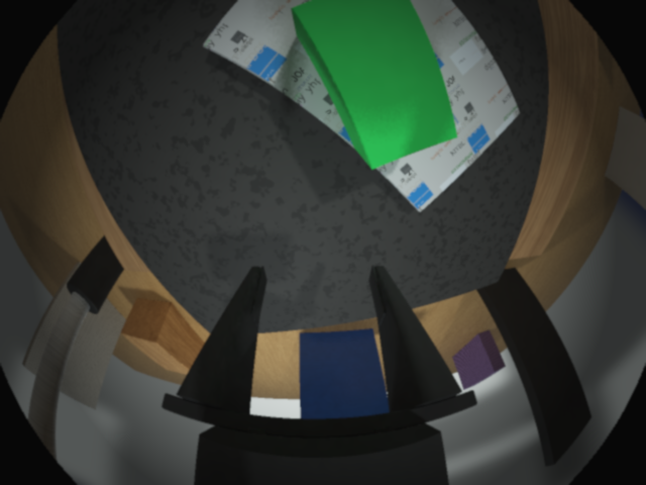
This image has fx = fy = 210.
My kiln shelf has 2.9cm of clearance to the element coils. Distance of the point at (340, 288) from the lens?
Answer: 21.9cm.
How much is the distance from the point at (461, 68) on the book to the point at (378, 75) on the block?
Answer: 8.6cm.
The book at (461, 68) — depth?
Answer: 8.4cm.
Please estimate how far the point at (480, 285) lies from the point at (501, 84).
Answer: 25.9cm.
